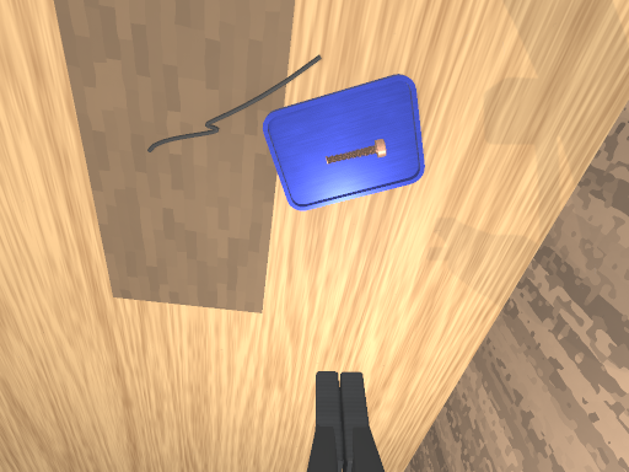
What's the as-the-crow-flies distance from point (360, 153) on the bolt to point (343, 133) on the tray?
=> approx. 2.9 centimeters
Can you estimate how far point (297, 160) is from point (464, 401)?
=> approx. 67.2 centimeters
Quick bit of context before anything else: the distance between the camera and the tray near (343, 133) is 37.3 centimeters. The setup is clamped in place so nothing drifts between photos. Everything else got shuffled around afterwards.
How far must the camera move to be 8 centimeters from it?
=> 29.3 centimeters
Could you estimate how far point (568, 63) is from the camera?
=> approx. 34.3 centimeters
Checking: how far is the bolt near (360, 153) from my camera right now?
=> approx. 37.2 centimeters
